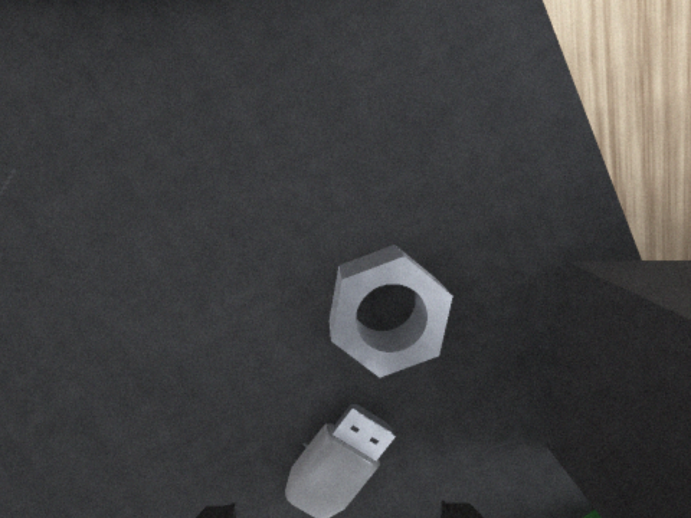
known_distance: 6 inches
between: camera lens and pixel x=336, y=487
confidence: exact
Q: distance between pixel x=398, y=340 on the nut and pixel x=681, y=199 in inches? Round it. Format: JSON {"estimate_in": 4}
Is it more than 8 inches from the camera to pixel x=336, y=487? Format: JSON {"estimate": false}
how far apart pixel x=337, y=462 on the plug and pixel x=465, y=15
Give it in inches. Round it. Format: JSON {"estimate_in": 5}
